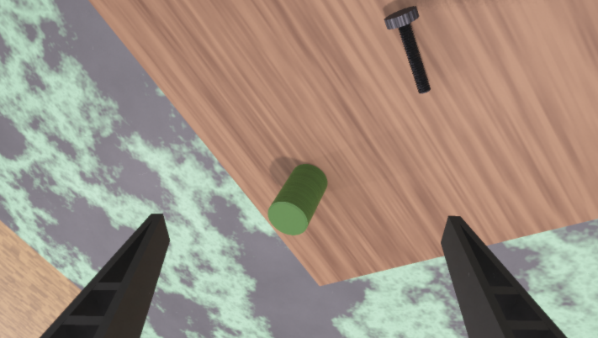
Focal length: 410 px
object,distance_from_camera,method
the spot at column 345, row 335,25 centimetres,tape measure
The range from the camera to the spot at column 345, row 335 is 25 centimetres.
